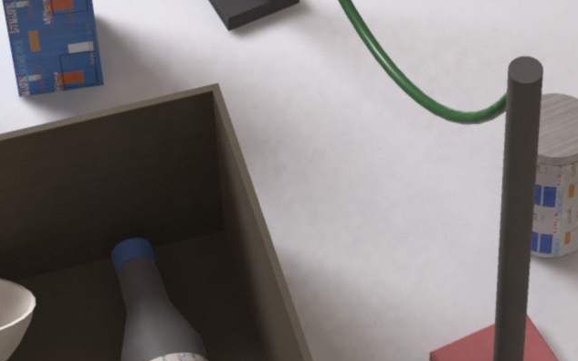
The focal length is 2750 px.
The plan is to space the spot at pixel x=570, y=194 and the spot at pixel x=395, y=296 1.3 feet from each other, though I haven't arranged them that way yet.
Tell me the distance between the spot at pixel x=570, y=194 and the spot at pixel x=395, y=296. 0.5 feet
